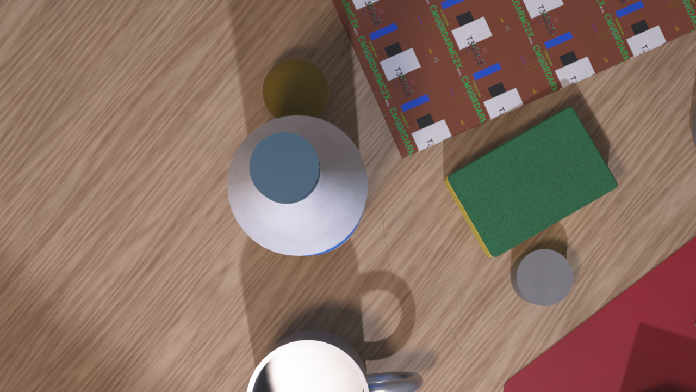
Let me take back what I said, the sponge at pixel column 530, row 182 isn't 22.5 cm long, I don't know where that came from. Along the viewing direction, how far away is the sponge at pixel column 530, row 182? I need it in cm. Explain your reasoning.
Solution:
True size ≈ 10.3 cm
Edges: (465, 220), (595, 145)
Apparent size = √((595 − 465)² + (220 − 145)²) = 150 px
Focal length ≈ 1030 px
Depth = focal length × true size ÷ apparent size = 1030 × 10.3 ÷ 150 = 70.7 cm
